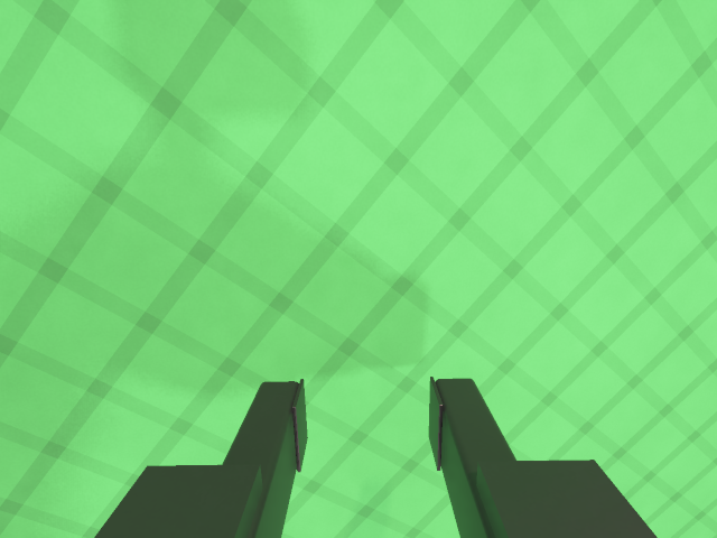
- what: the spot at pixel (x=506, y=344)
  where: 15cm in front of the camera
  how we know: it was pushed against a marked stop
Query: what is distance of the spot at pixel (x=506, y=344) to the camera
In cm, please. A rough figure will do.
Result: 15cm
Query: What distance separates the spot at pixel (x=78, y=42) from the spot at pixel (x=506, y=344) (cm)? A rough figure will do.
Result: 17cm
